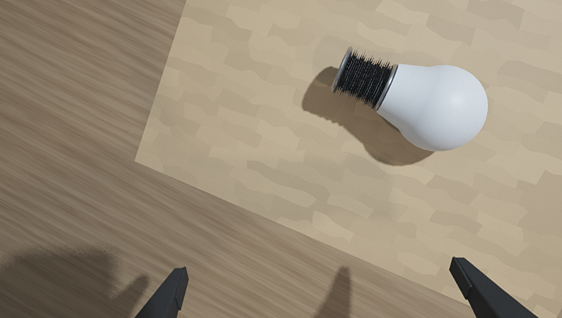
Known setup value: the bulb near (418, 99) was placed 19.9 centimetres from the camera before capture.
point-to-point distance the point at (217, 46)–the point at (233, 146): 7.3 centimetres
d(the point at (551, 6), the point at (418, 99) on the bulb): 11.4 centimetres
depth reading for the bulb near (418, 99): 19.9 centimetres
